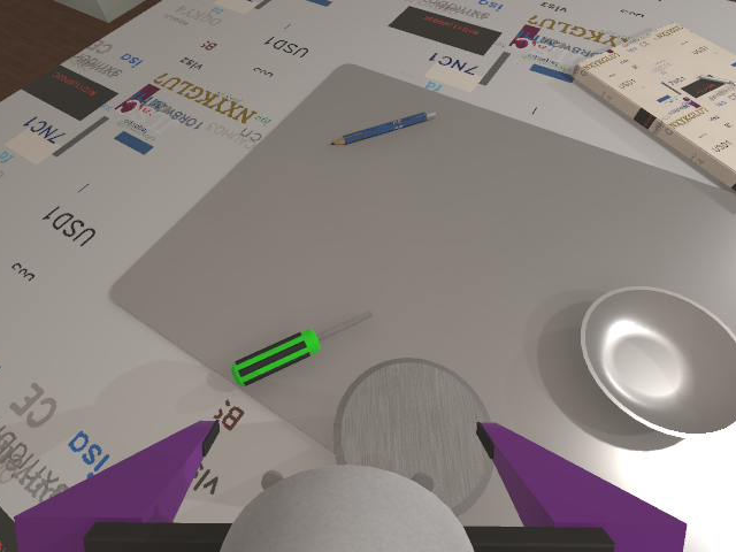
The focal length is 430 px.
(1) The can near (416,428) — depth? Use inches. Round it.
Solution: ~8 inches
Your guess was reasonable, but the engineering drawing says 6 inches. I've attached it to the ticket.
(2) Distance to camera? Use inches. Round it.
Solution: 6 inches
